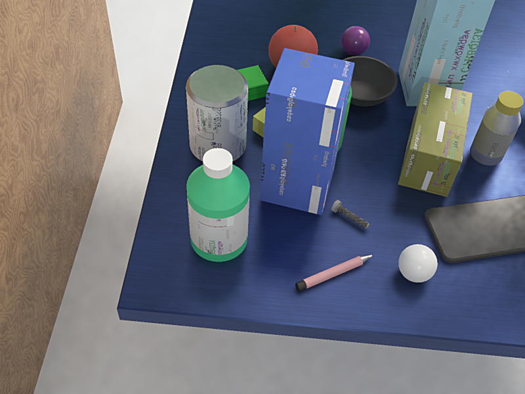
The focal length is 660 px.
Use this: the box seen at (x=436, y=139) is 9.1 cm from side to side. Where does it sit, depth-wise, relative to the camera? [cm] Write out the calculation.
True size = 9.1 cm (as stated)
Opposite edges: (409, 133), (464, 145)
Apparent size = sqrt((464 - 409)**2 + (145 - 133)**2) = 56 px
Depth = focal length * true size / apparent size = 660 * 9.1 / 56 = 107.2 cm
